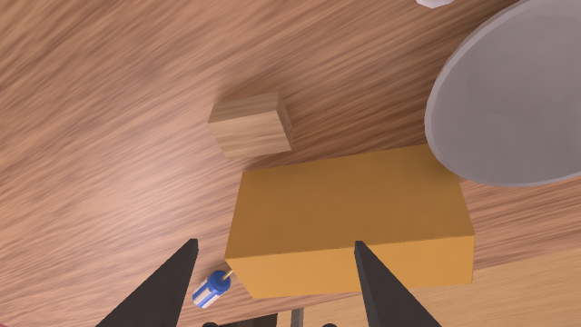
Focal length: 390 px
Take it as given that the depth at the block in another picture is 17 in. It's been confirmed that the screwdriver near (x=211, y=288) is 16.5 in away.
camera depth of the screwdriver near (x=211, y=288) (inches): 16.5
